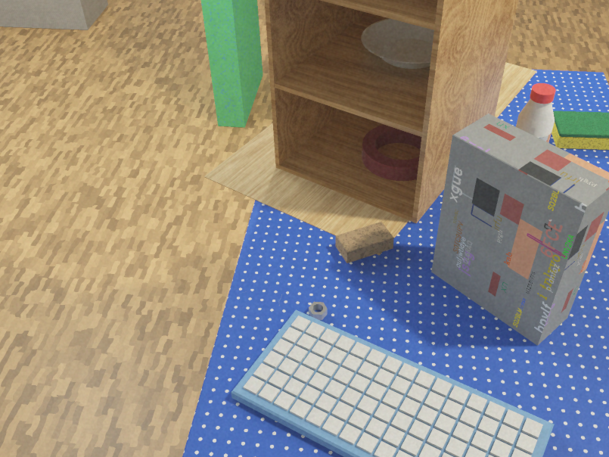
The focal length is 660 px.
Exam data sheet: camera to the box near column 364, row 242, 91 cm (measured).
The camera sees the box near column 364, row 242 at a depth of 91 cm.
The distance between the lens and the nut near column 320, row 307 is 85 cm.
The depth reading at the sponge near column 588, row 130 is 108 cm.
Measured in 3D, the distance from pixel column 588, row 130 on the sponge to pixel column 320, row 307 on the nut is 57 cm.
